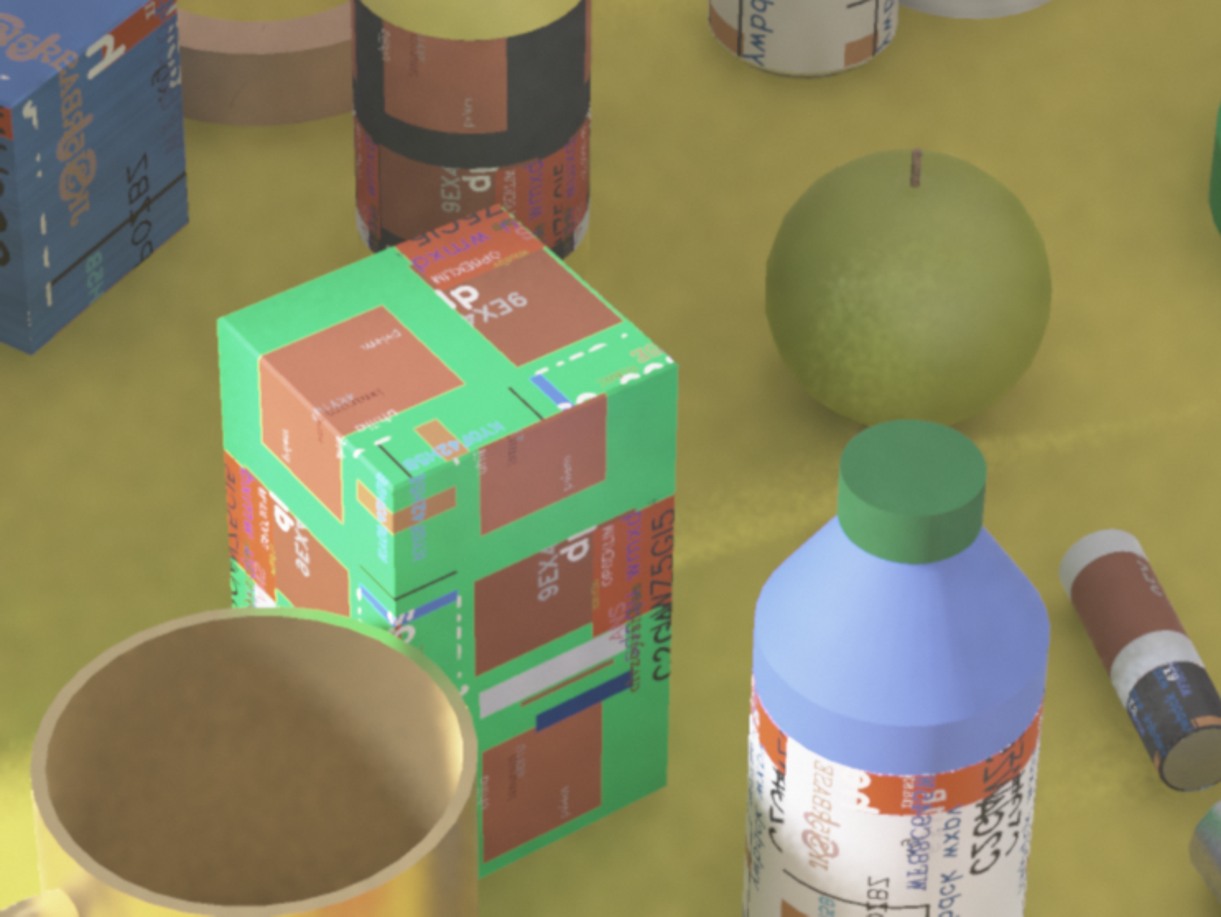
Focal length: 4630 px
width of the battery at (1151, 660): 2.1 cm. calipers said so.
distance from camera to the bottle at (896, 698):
95.4 cm
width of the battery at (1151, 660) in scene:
2.1 cm
